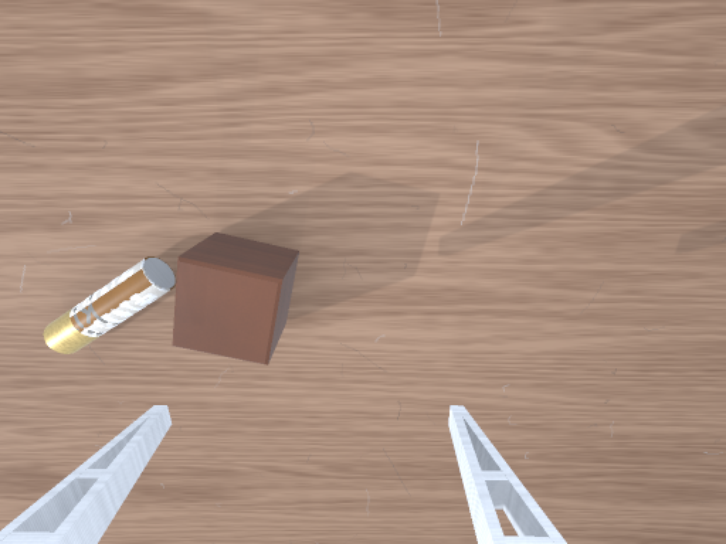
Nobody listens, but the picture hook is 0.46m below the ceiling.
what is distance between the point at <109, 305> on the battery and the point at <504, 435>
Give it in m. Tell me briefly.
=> Somewhere around 0.22m.
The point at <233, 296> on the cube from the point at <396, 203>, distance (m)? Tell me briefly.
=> About 0.08m apart.
